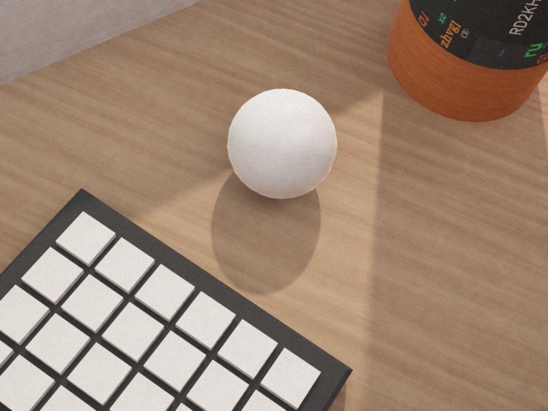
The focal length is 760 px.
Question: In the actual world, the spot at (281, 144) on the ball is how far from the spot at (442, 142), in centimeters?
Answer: 9.6 cm

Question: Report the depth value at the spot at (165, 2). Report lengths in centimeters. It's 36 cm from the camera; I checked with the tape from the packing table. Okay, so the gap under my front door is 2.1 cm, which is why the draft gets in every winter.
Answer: 36 cm

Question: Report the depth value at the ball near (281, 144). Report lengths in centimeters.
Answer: 29.2 cm

